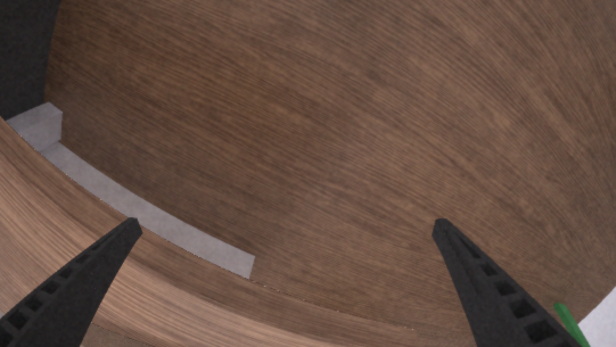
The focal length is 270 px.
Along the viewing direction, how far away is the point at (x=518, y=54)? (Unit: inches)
31.9 inches
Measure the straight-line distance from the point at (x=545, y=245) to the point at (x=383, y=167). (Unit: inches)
53.7 inches
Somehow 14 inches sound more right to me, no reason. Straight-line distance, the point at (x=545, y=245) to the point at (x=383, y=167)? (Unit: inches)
53.7 inches
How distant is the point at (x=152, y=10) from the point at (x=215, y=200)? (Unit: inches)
34.2 inches
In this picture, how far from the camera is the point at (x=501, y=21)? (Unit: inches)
30 inches
